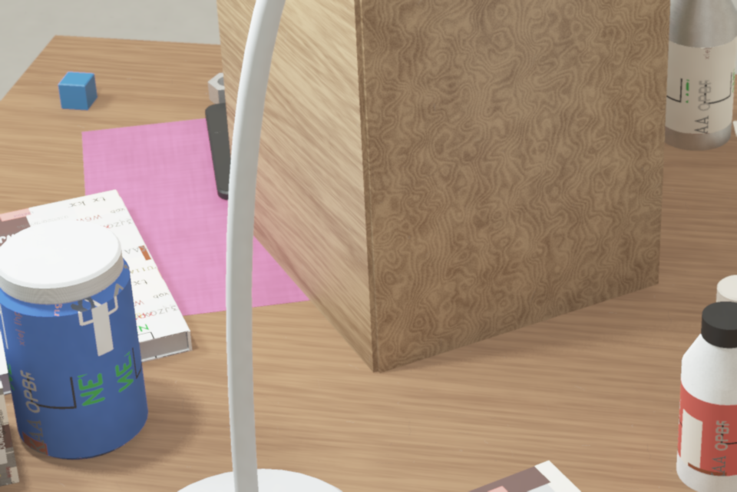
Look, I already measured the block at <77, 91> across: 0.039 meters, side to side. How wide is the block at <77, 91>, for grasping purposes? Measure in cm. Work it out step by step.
True span = 3.9 cm, as given
No estimate is needed, so the answer is 3.9 cm.
